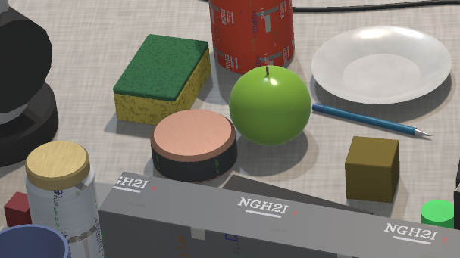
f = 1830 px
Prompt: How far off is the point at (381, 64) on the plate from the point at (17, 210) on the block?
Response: 0.43 meters

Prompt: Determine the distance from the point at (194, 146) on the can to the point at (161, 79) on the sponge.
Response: 0.12 meters

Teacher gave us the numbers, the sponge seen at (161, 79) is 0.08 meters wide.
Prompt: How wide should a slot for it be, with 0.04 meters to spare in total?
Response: 0.12 meters

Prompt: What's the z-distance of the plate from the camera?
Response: 1.97 meters

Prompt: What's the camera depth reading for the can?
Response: 1.83 meters

